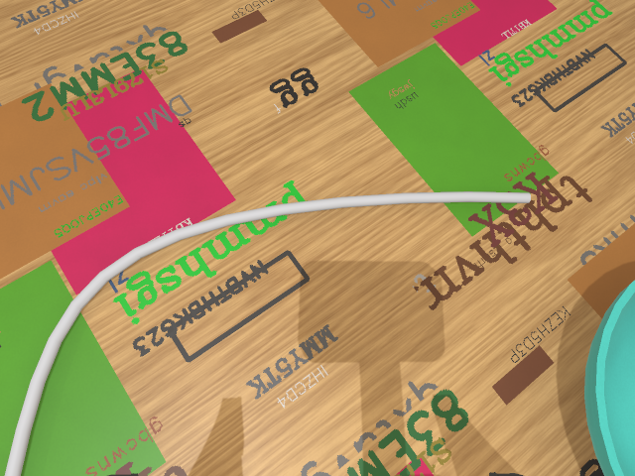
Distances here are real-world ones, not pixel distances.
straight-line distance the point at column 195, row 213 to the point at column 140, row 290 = 0.04m
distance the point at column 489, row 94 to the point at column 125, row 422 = 0.24m
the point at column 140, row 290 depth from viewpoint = 0.2m
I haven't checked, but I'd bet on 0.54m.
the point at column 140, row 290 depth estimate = 0.2m
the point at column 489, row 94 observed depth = 0.25m
